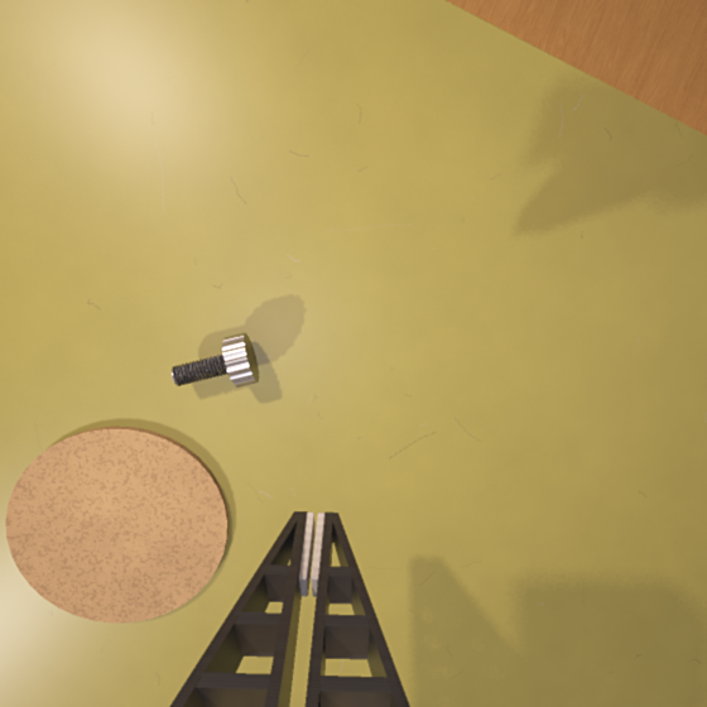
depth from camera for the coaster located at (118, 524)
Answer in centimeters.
19.7 cm
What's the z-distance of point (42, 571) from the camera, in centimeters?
19.6 cm
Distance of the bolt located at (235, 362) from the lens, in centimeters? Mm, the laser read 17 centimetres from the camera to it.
17 cm
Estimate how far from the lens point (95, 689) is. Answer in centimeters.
21 cm
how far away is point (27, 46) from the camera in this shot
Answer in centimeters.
16.6 cm
